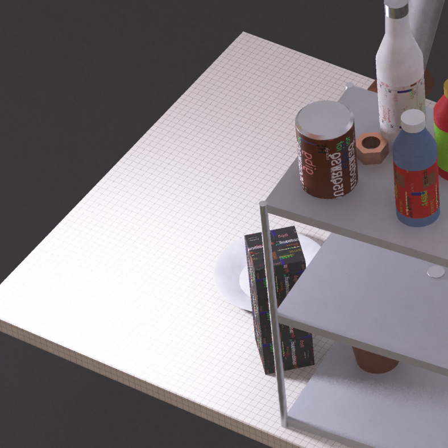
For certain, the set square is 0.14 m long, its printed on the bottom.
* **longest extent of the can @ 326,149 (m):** 0.13
